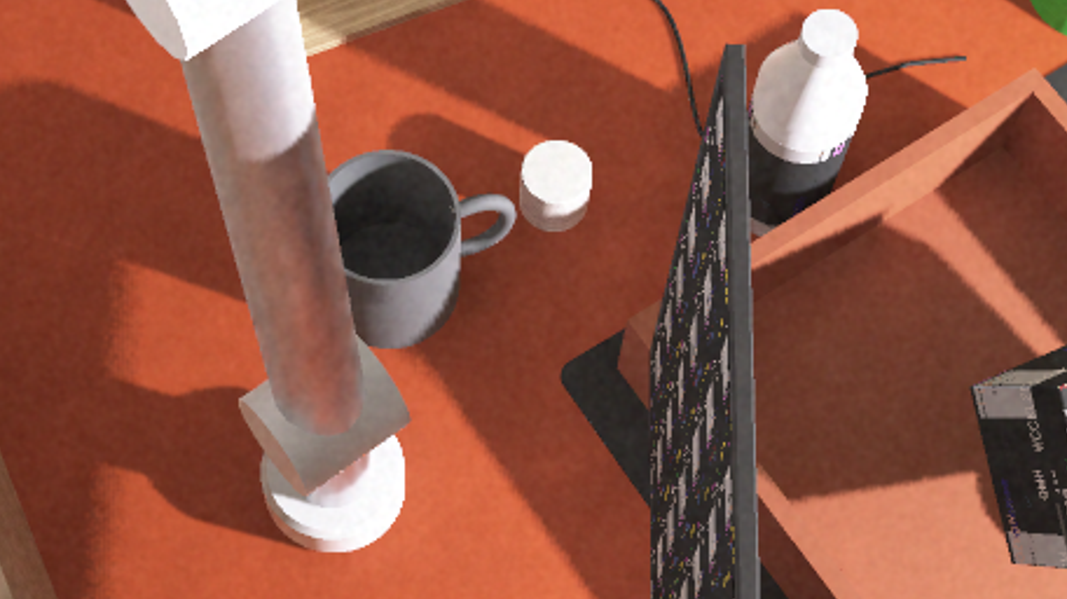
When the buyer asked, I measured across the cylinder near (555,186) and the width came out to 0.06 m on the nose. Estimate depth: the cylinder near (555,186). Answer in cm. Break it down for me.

Physical size = 6.0 cm (as stated)
Endpoints: (520, 186), (588, 186)
Apparent size = 588 - 520 = 68 px
Focal length ≈ 2150 px
Distance = focal length × physical size / apparent size = 2150 × 6.0 / 68 = 189.7 cm
